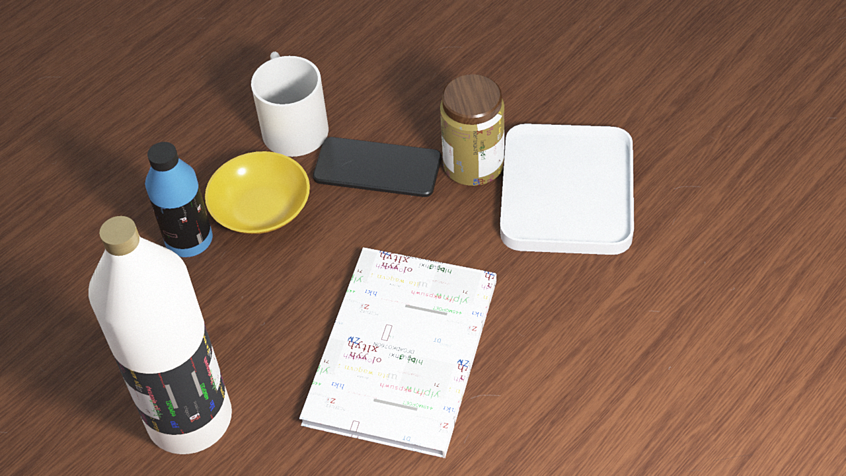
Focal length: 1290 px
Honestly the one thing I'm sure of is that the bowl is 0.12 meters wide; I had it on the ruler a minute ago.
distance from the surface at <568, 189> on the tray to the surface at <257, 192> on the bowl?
0.36 meters.
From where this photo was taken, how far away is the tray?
1.5 meters.
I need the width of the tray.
0.15 meters.
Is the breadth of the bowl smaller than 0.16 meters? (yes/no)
Yes.
